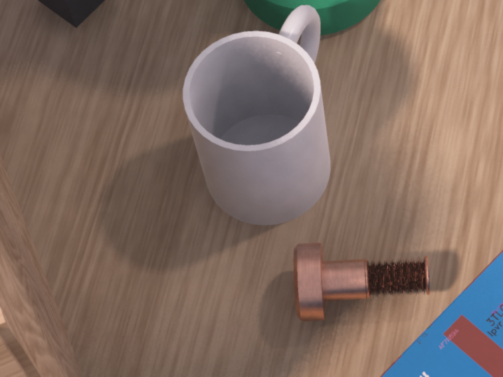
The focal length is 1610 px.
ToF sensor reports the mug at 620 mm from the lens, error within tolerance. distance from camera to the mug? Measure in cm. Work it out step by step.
Depth = 62.0 cm (your figure)
So the depth is 62.0 cm.
